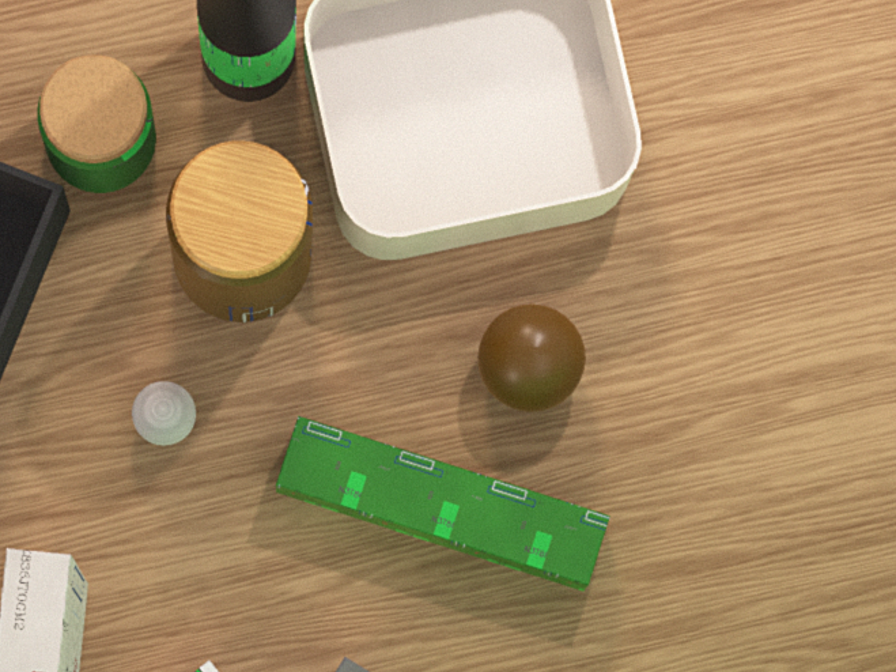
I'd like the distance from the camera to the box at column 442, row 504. 2.14 m
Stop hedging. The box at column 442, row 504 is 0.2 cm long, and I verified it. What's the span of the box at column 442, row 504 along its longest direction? That 0.2 cm doesn't fit this picture. I'd estimate 0.2 m.
